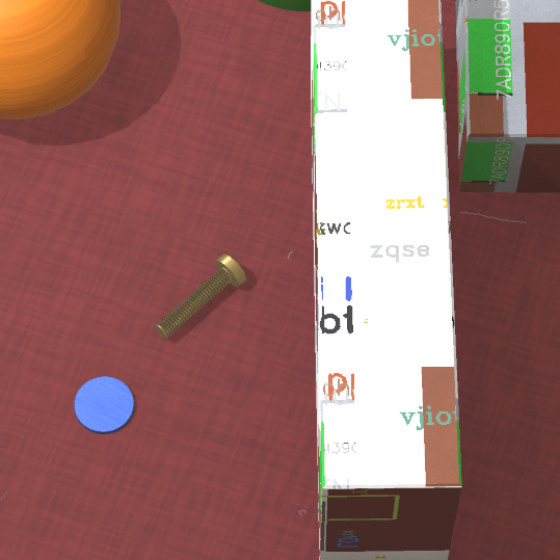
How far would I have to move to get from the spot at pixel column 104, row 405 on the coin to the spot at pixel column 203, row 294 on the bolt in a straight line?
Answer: 4.9cm
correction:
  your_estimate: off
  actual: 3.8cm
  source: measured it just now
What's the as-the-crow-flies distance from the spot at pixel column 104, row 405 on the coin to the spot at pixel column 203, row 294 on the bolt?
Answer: 3.8cm
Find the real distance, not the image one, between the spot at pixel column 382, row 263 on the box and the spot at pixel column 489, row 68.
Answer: 8.3cm
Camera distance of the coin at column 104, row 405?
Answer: 57.6cm
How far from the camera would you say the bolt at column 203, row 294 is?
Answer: 58.3cm
